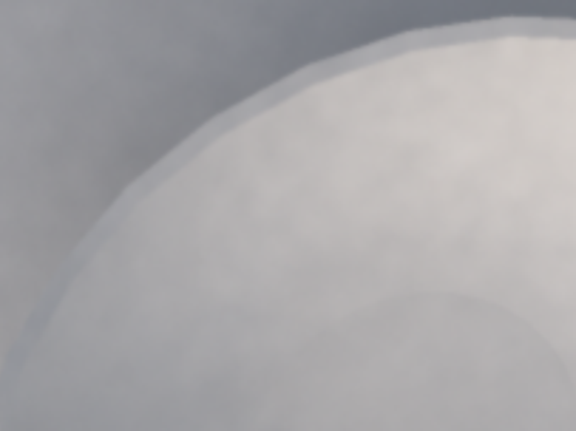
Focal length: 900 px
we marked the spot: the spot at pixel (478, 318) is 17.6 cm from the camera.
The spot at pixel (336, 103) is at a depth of 13.5 cm.
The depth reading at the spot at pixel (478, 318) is 17.6 cm.
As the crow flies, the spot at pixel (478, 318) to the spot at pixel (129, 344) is 6.9 cm.
